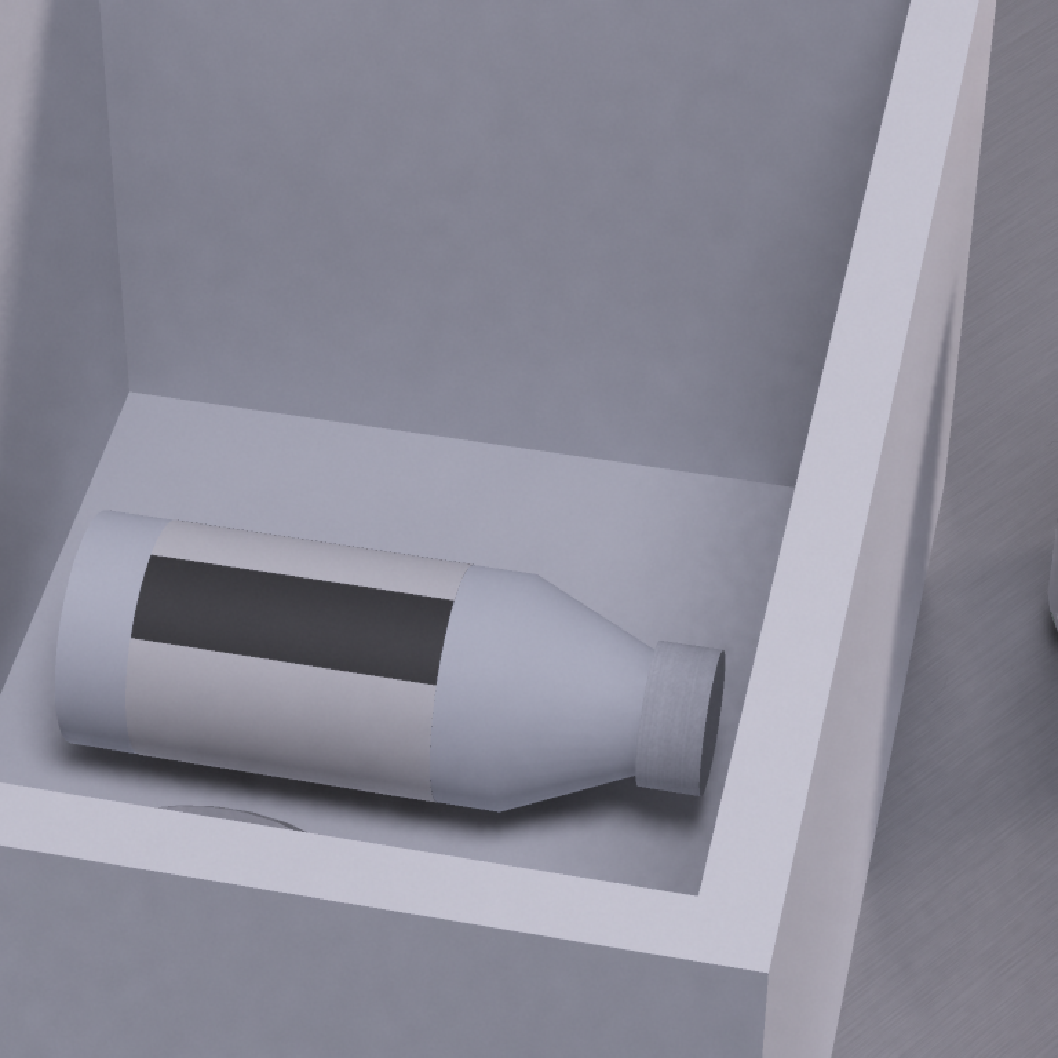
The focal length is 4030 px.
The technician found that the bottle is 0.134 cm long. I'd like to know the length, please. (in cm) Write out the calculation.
0.134 cm can't be right, so I'll go by the picture.
Depth ≈ 81.3 cm
Endpoints: (61, 622), (717, 723)
Size in the image = sqrt((717 - 61)^2 + (723 - 622)^2) = 664 px
Actual size = depth * size in the image / focal length = 81.3 * 664 / 4030 = 13.4 cm
